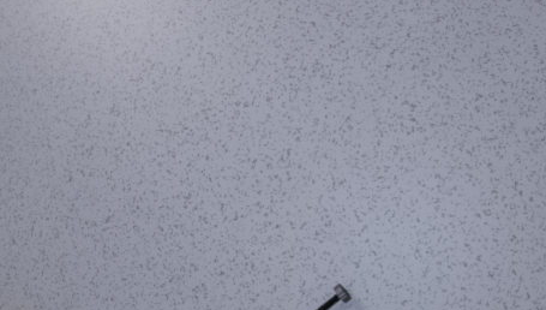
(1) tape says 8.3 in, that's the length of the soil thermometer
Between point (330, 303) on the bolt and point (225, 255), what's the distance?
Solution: 2.4 in
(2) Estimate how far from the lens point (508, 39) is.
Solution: 9.6 in
